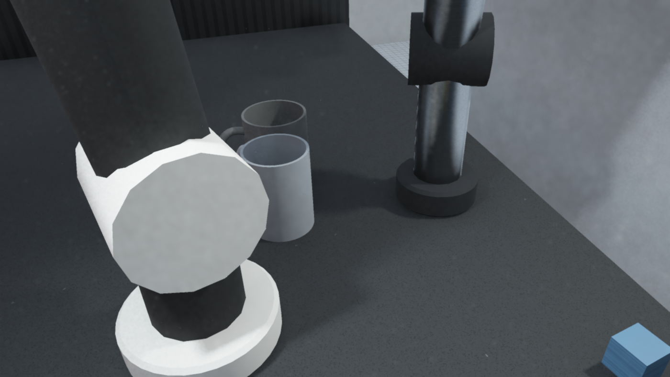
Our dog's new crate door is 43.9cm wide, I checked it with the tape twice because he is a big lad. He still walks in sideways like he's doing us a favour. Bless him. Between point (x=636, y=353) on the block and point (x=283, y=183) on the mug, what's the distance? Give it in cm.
34.4cm

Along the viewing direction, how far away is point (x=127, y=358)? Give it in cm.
40.1cm

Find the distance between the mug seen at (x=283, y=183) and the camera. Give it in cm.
52.5cm

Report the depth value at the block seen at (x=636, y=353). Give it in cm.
38.8cm

